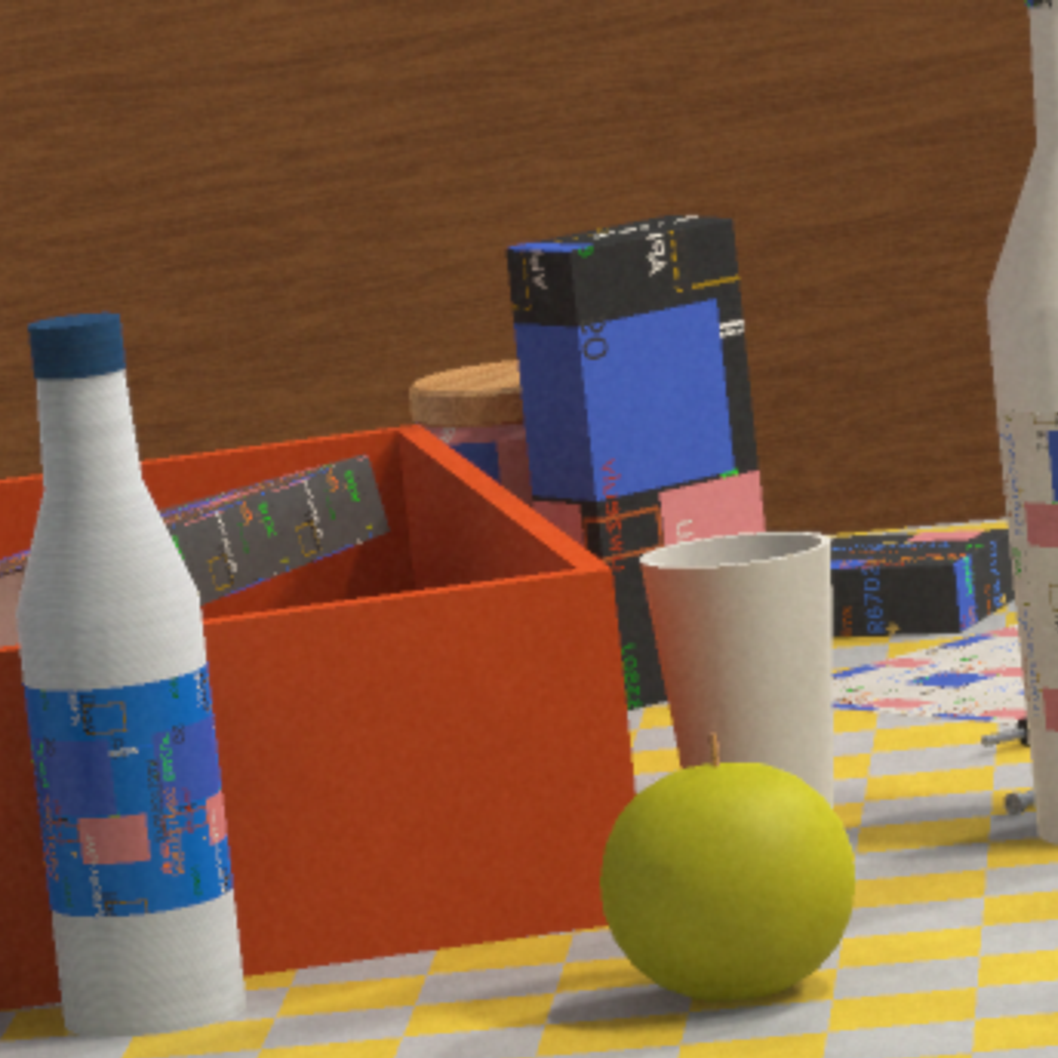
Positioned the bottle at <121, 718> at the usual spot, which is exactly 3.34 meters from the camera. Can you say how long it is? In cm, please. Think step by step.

Distance = 334.0 cm, as given
Edge pixels: (73, 315), (157, 1032)
Apparent size = √((157 - 73)² + (1032 - 315)²) = 722 px
Focal length ≈ 7940 px
Actual size = distance · apparent size / focal length = 334.0 · 722 / 7940 = 30.4 cm
